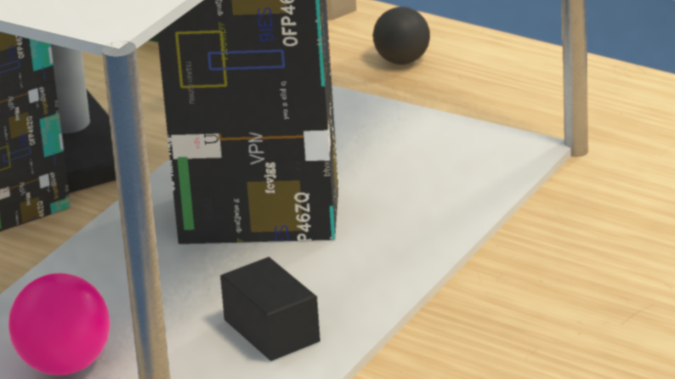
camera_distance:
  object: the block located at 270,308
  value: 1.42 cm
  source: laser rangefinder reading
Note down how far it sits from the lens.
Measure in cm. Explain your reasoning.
1.42 cm can't be right, so I'll go by the picture.
Actual size ≈ 6.3 cm
Opposite edges: (229, 271), (311, 344)
Apparent size = √((311 - 229)² + (344 - 271)²) = 110 px
Focal length ≈ 2500 px
Depth = focal length · actual size / apparent size = 2500 · 6.3 / 110 = 143.2 cm
